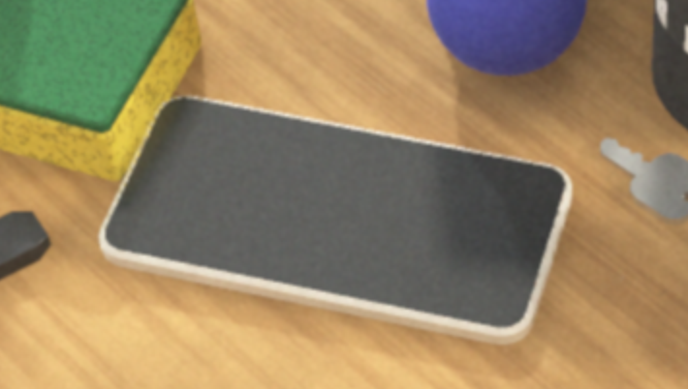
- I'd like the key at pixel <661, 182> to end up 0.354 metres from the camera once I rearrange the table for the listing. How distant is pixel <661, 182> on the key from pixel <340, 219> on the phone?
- 0.111 metres
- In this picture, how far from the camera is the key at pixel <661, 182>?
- 0.739 metres
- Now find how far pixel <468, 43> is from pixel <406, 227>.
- 0.069 metres
